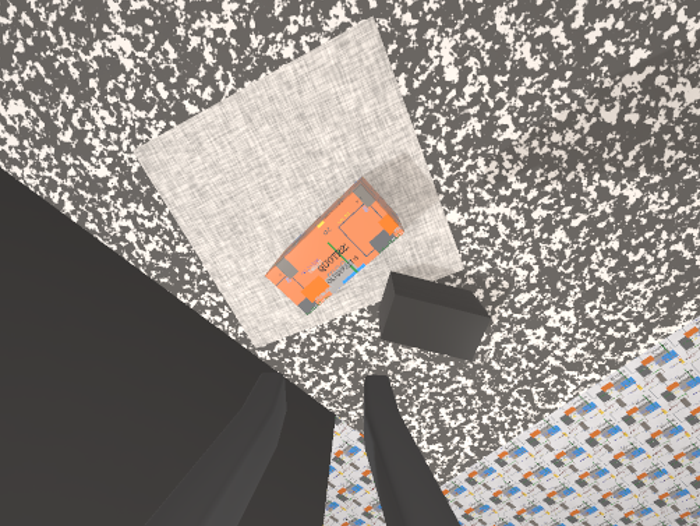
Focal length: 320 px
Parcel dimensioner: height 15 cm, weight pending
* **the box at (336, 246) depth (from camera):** 29.4 cm
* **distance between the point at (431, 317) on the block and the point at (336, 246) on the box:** 12.5 cm
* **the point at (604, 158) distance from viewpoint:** 33.5 cm
